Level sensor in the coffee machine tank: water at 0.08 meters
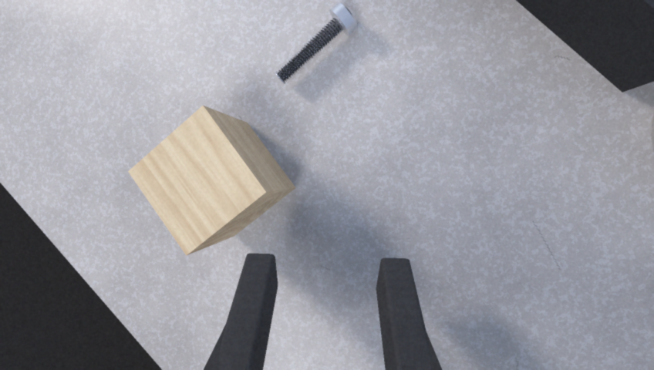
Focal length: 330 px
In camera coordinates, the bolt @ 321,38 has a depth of 0.12 meters.
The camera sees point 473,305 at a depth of 0.12 meters.
